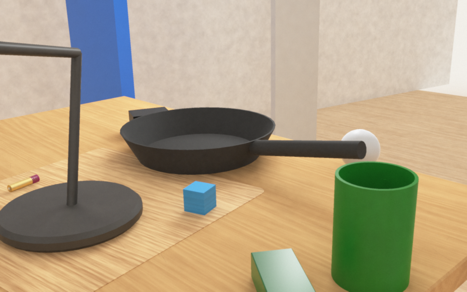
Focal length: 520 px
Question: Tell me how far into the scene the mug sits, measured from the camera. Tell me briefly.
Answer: Seen from the camera, the mug lies at a depth of 0.426 m.

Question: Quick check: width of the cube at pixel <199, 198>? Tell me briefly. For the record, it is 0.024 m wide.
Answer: The physical width of the cube at pixel <199, 198> comes out to 0.024 m.

